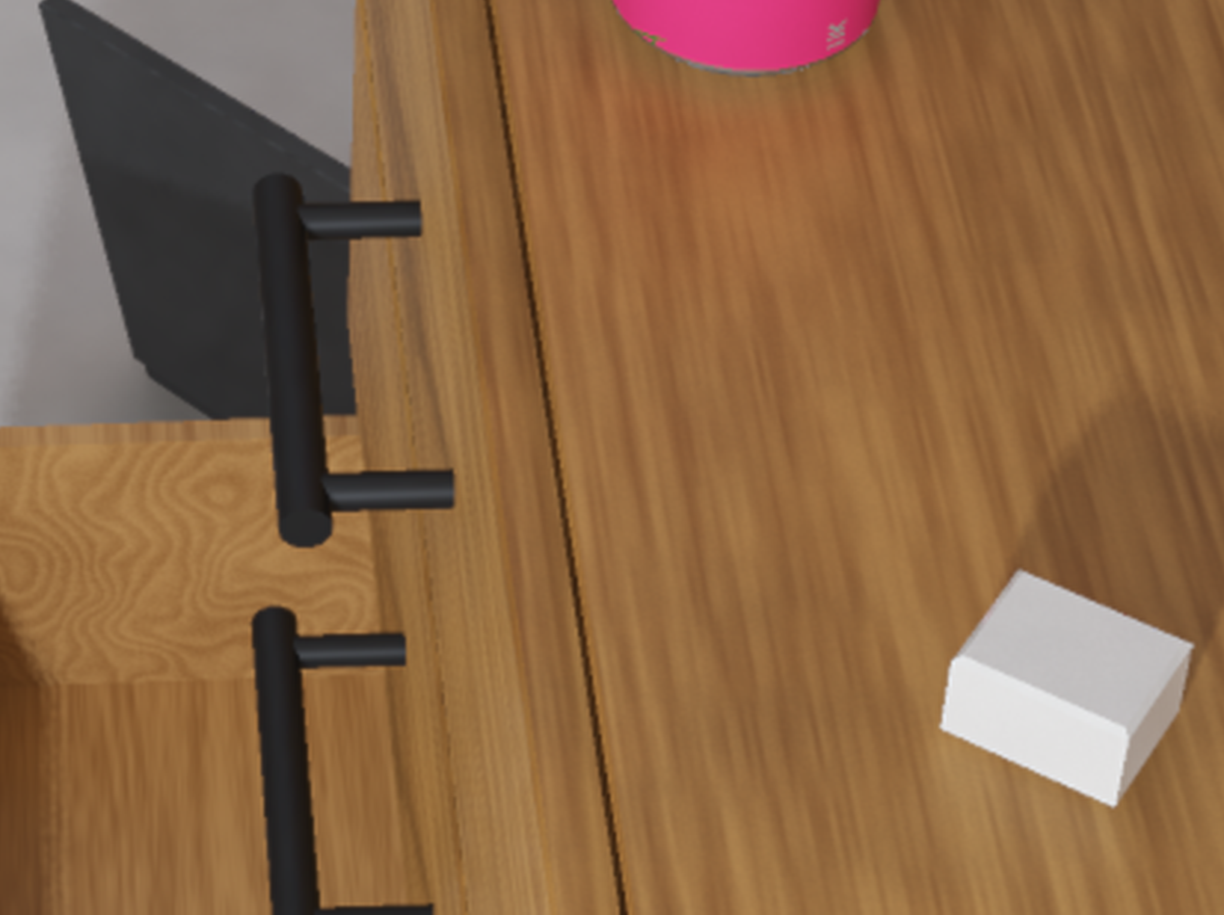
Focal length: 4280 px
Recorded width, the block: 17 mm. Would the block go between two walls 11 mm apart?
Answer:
No.
